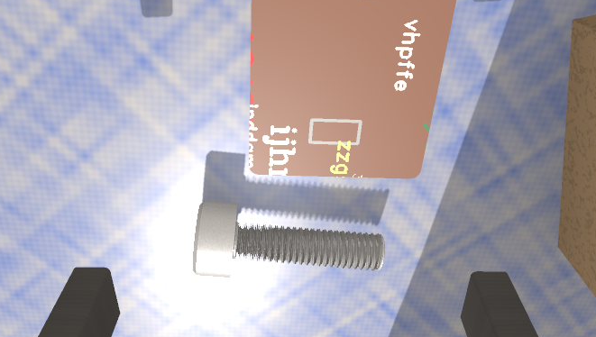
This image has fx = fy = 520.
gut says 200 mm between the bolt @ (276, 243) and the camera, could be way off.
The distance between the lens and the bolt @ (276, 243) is 159 mm.
